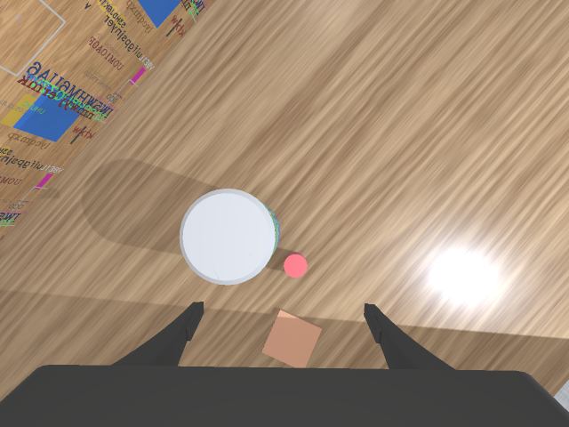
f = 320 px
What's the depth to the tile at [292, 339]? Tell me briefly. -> The tile at [292, 339] is at a depth of 13.4 inches.
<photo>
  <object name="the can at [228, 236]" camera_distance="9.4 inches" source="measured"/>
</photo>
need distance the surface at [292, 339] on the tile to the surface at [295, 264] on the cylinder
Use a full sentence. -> From the surface at [292, 339] on the tile to the surface at [295, 264] on the cylinder it is 3.2 inches.
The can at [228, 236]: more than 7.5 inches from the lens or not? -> Yes.
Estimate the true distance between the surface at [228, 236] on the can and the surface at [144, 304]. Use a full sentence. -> The surface at [228, 236] on the can and the surface at [144, 304] are 6.9 inches apart.
